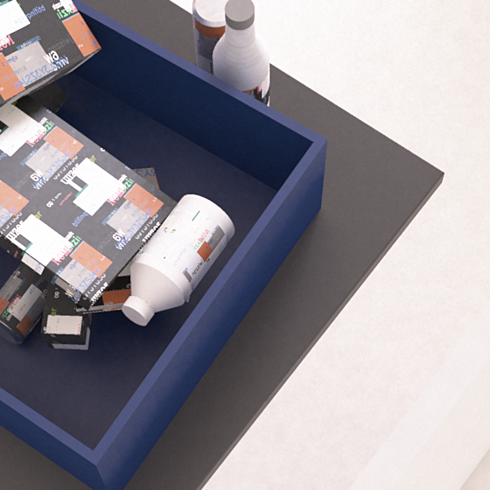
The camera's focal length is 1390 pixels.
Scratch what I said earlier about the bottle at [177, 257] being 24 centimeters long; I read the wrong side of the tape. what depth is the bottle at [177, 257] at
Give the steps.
Real size ≈ 14.4 cm
Edge pixels: (130, 319), (216, 205)
Size in the image = √((216 - 130)² + (319 - 205)²) = 143 px
Distance from the camera = focal length × real size / size in the image = 1390 × 14.4 / 143 = 140.0 cm
